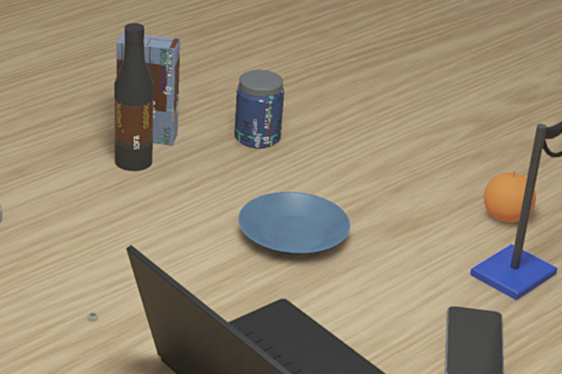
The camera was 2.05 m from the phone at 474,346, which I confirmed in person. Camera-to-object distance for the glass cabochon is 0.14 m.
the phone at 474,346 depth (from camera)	2.05 m
